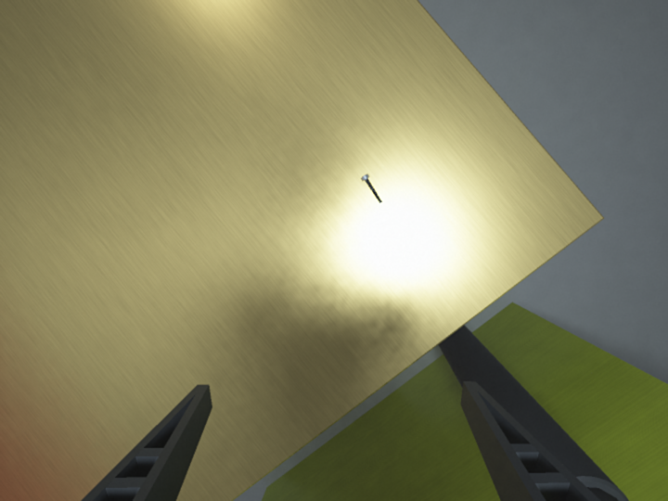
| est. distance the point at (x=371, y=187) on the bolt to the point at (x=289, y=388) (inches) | 9 |
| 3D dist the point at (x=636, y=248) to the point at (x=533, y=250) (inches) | 42 |
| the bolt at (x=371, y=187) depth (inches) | 15 |
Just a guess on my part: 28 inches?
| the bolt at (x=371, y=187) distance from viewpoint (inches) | 15 |
